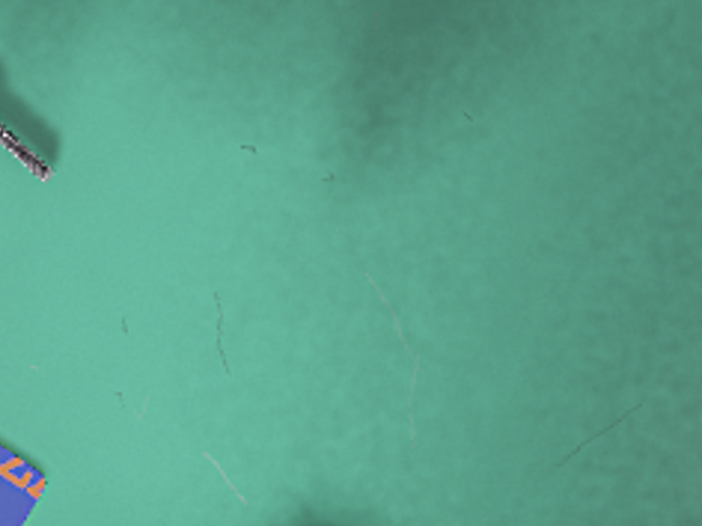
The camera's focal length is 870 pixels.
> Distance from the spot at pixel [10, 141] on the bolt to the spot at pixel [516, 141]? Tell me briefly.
Roughly 0.118 m.
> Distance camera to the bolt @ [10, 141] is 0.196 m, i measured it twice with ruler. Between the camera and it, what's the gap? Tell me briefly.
No need to estimate: it's 0.196 m.
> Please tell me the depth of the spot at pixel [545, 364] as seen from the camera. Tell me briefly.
It's 0.204 m away.
